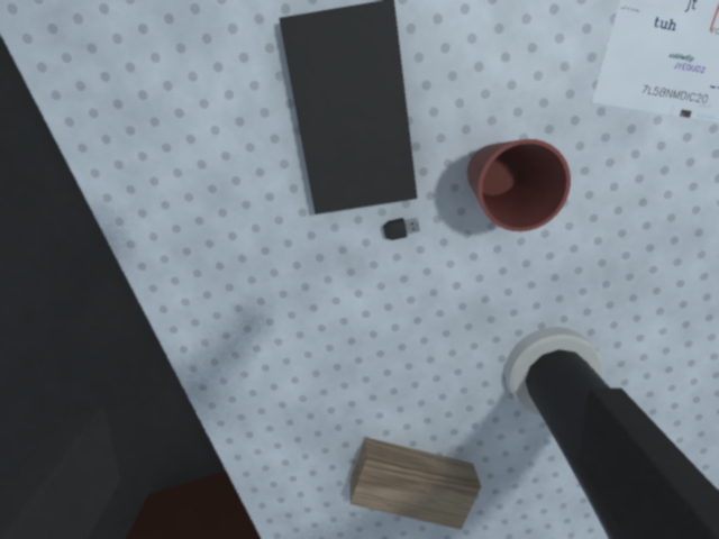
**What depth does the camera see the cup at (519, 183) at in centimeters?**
42.9 centimeters

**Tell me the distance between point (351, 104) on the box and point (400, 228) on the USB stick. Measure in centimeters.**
11.2 centimeters

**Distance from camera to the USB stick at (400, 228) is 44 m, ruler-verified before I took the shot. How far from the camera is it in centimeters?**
It looks closer to 44.2 centimeters, so I'd double-check that 44 m.

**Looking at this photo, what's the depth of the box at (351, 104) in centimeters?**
39.8 centimeters

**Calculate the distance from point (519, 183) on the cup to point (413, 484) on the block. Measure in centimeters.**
30.6 centimeters

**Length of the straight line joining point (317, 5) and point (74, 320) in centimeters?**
130 centimeters

